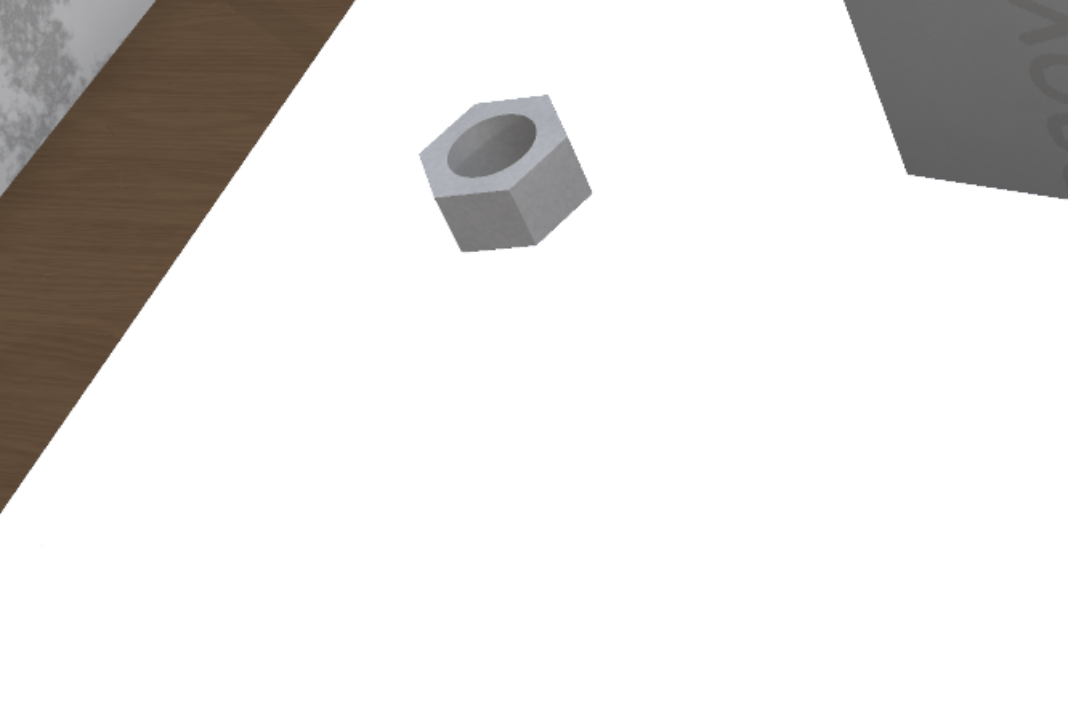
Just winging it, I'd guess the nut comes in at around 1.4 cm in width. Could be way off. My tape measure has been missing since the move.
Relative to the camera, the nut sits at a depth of 36.8 cm.
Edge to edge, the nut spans 1.9 cm.
